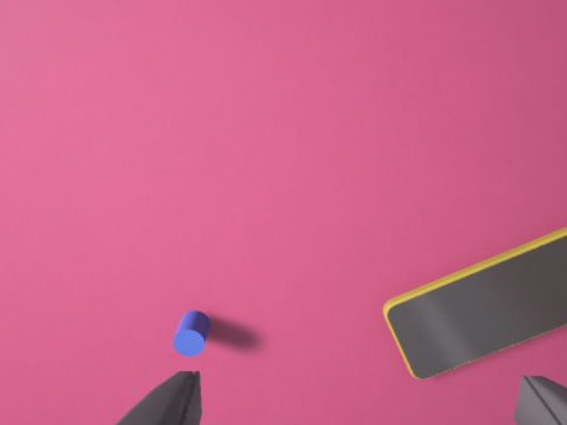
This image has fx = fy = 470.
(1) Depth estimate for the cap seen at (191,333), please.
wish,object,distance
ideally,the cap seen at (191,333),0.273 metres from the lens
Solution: 0.309 metres
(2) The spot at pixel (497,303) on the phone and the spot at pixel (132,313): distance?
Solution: 0.253 metres
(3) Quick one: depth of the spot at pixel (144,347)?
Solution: 0.341 metres
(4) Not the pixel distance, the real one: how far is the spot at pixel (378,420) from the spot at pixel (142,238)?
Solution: 0.224 metres
